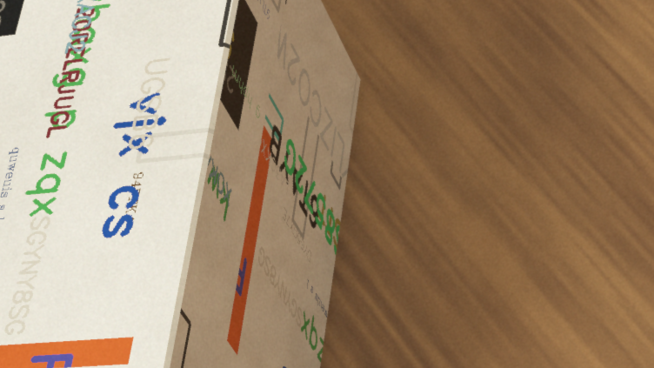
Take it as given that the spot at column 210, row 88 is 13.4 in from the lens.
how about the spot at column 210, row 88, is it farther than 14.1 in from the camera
No
